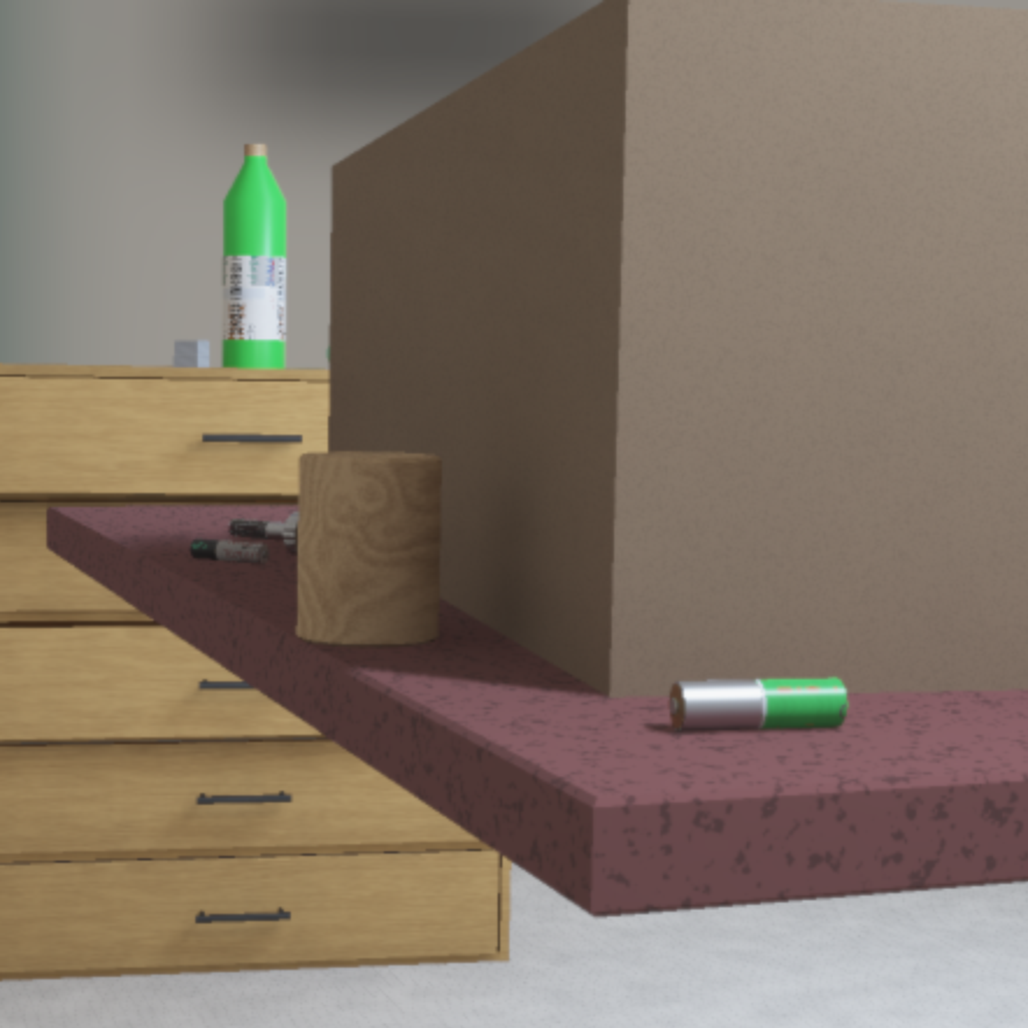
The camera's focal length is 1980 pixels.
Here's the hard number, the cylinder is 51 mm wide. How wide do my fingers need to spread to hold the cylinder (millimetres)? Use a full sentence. For the cylinder, the width is 51 mm.
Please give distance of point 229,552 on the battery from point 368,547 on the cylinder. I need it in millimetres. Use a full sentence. The Euclidean distance from point 229,552 on the battery to point 368,547 on the cylinder measures 303 mm.
